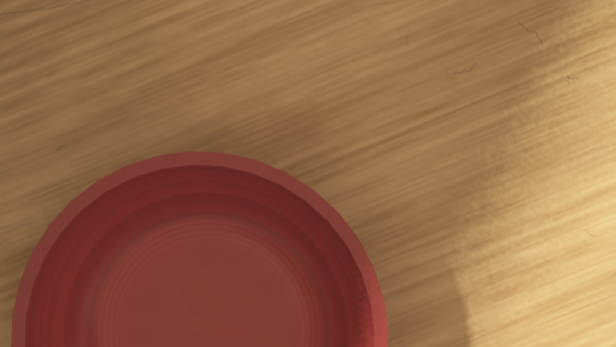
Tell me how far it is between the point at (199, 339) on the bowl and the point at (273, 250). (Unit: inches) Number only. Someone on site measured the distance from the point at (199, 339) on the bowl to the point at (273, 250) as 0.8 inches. 0.8
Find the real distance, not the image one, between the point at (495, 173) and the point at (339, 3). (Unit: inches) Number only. 1.6
